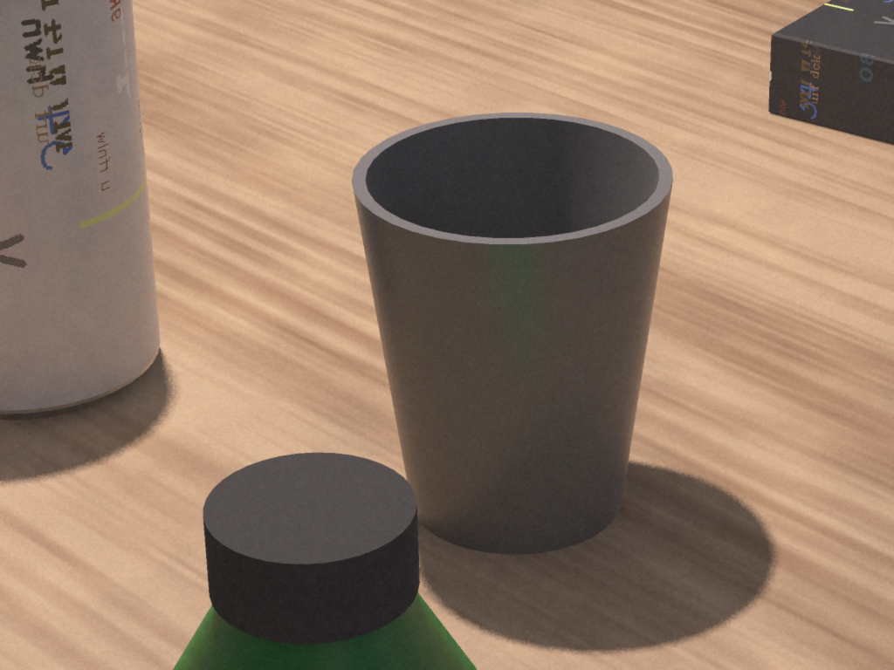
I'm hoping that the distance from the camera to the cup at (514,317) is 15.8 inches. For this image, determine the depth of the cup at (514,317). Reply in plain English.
Estimated at 21.9 inches.
